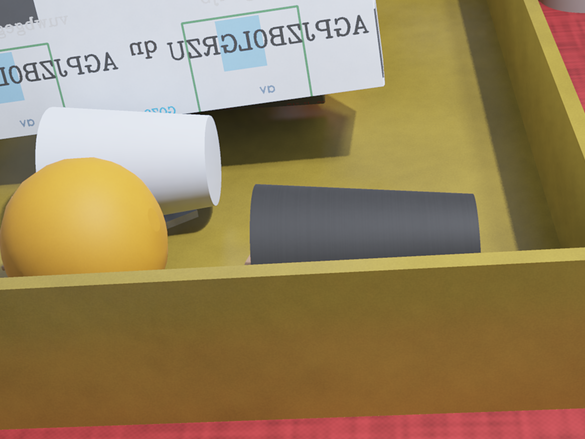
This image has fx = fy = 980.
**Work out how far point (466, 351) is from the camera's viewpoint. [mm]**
Around 384 mm.

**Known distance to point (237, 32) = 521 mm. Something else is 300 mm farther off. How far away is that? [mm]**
821 mm.

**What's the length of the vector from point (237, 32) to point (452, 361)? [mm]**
Around 224 mm.

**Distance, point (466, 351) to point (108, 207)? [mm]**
Around 164 mm.

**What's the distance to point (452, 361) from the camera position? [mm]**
Around 388 mm.

